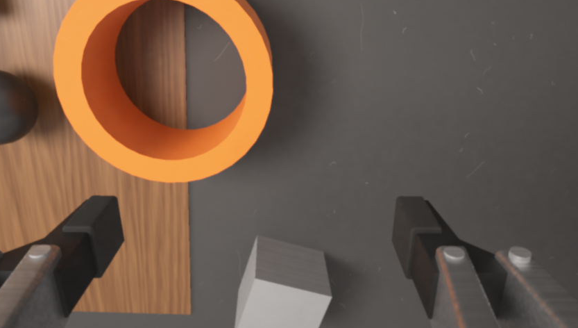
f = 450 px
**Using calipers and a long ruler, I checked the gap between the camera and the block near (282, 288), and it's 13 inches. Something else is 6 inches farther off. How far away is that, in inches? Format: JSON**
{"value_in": 19}

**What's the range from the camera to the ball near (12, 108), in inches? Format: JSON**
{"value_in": 11.3}

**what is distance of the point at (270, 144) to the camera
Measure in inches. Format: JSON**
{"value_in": 13.8}

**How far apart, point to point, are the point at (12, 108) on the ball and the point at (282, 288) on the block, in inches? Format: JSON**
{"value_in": 8.7}

